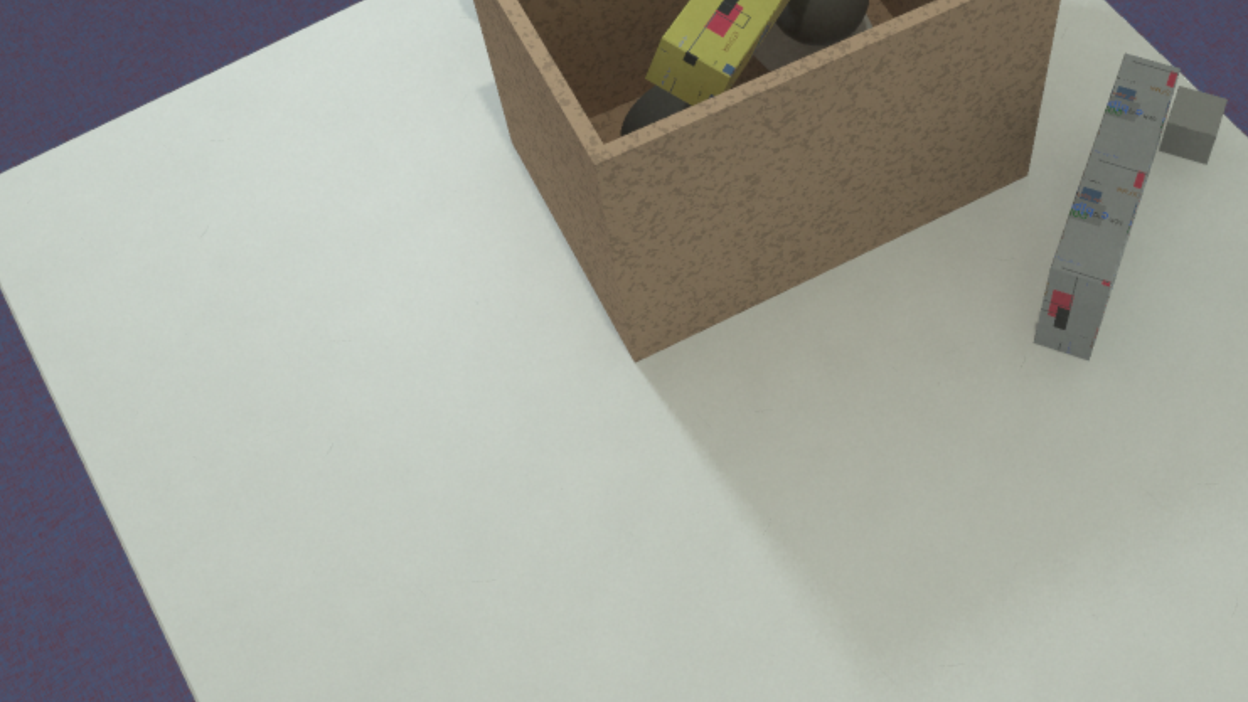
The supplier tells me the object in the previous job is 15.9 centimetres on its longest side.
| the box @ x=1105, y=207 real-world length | 19.8 centimetres |
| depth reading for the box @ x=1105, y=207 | 98.4 centimetres |
